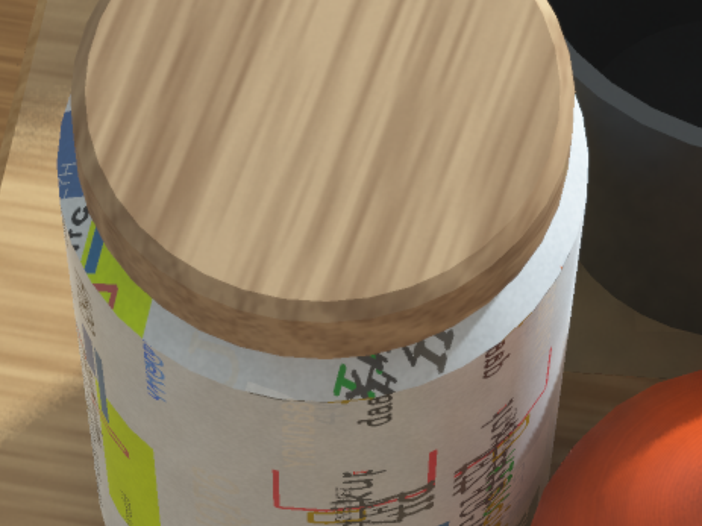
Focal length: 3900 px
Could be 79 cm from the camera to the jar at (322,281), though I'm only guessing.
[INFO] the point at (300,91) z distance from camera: 50 cm
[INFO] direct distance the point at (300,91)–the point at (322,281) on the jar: 3 cm
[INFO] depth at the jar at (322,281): 49 cm
